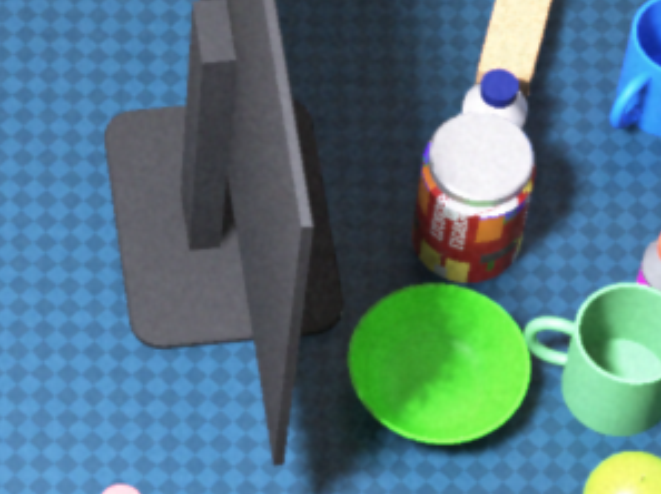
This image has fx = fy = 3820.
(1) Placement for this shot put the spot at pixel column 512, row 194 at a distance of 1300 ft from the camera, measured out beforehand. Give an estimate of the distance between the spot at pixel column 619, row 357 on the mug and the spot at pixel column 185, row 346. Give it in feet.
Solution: 1.1 ft
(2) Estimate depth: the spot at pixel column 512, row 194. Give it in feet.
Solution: Roughly 9.7 ft. The 1300 ft figure must have the wrong number or unit.
